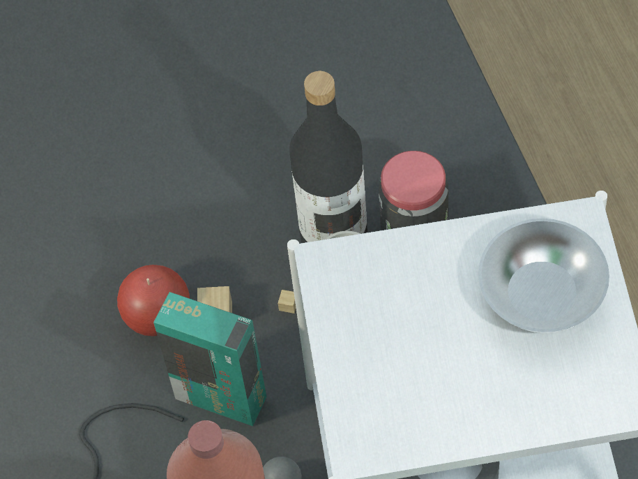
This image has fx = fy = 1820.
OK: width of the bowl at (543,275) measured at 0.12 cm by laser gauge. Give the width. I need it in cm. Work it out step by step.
0.12 cm can't be right, so I'll go by the picture.
Depth ≈ 166.5 cm
Edge pixels: (478, 275), (609, 275)
Size in the image = 609 - 478 = 131 px
True size = depth * size in the image / focal length = 166.5 * 131 / 1820 = 12.0 cm
